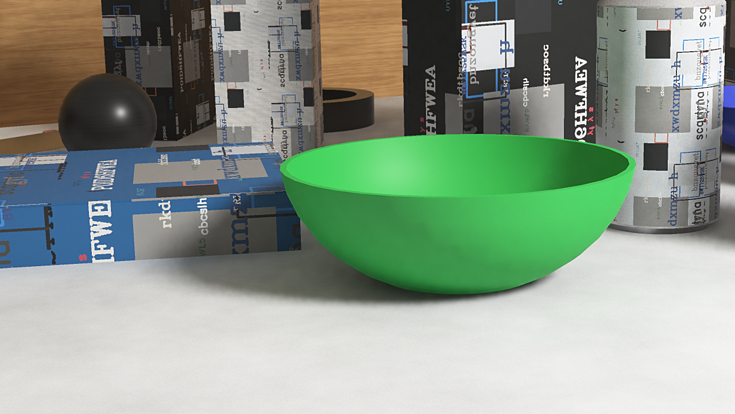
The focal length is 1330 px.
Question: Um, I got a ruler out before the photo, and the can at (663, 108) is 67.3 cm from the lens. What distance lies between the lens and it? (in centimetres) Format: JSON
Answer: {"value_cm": 67.3}

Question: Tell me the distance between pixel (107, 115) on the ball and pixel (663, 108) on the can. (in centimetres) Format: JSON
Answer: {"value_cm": 38.1}

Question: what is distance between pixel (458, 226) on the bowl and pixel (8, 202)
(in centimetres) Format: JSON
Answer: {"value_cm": 24.7}

